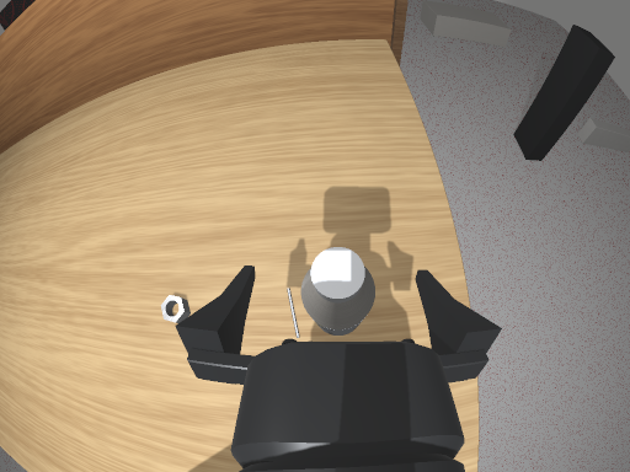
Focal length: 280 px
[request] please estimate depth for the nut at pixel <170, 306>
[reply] Approximately 31.7 cm.
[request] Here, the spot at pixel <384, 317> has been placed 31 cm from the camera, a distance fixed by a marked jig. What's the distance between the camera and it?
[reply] It's 31 cm away.
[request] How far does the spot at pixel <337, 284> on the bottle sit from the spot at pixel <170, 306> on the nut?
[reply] It comes to 27.3 cm.
